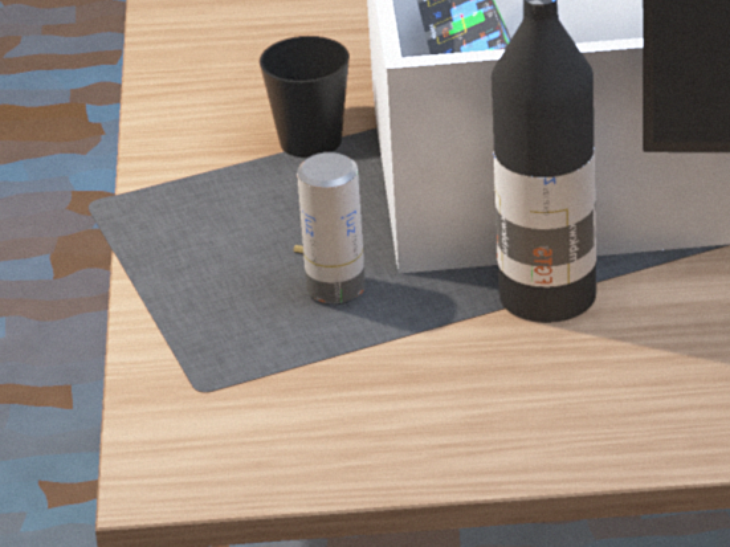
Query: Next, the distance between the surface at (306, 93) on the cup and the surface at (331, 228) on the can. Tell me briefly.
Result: Somewhere around 24cm.
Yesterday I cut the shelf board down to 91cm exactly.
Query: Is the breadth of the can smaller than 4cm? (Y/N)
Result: N.
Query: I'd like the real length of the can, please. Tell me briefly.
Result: 14cm or so.
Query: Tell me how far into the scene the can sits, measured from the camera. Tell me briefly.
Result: Around 264cm.
